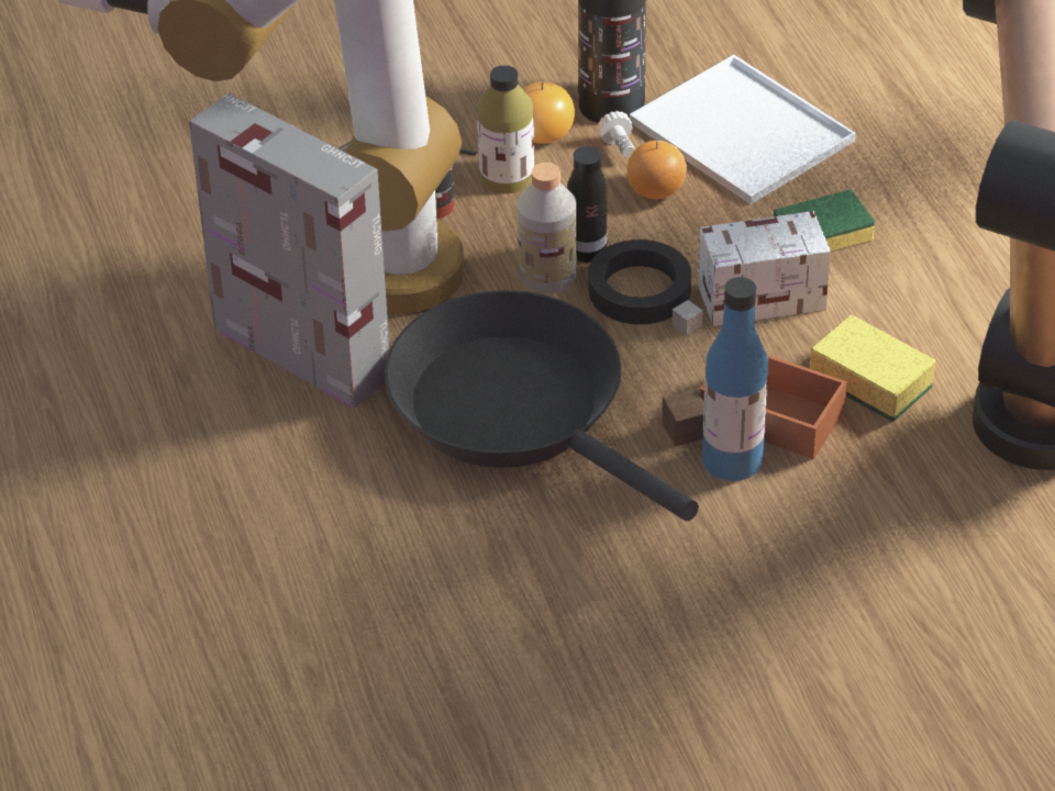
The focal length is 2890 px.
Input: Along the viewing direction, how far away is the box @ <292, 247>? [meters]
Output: 2.85 meters
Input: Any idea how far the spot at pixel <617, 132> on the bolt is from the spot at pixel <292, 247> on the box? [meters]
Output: 0.52 meters
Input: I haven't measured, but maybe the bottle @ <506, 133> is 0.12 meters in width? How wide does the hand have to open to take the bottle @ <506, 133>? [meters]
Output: 0.06 meters
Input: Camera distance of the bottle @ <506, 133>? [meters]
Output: 3.13 meters
